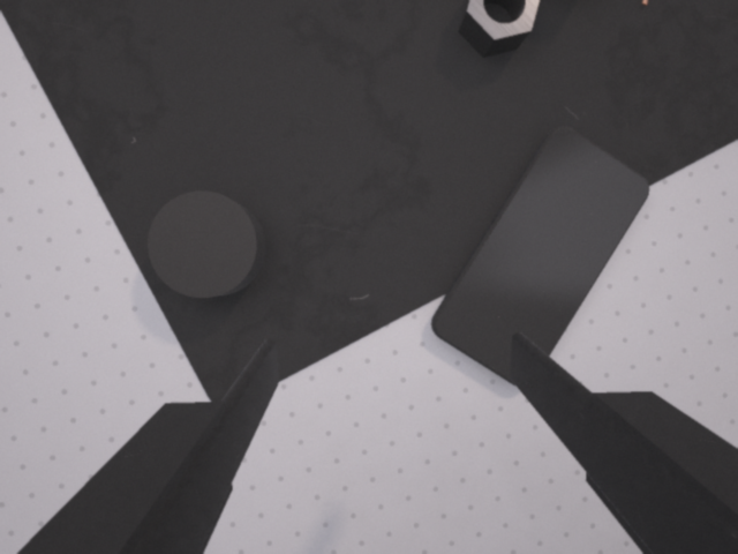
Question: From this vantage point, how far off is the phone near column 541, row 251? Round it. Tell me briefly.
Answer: Roughly 0.25 m from the viewpoint.

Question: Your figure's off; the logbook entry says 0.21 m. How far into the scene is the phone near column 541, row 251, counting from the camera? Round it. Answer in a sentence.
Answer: It's 0.21 m, as stated.

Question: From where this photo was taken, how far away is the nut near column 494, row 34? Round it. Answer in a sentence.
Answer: It's 0.2 m away.

